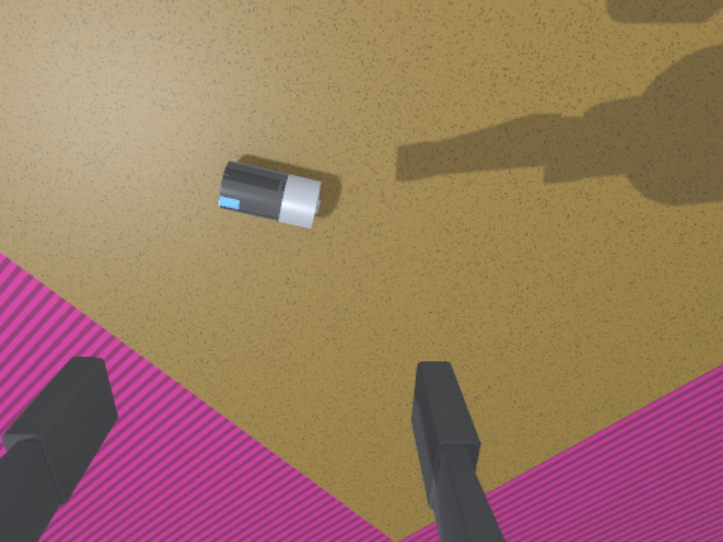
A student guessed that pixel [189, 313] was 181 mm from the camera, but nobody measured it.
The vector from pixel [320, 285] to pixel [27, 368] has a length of 1150 mm.
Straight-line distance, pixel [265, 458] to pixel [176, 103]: 1187 mm.
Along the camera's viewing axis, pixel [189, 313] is 287 mm out.
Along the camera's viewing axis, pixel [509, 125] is 245 mm out.
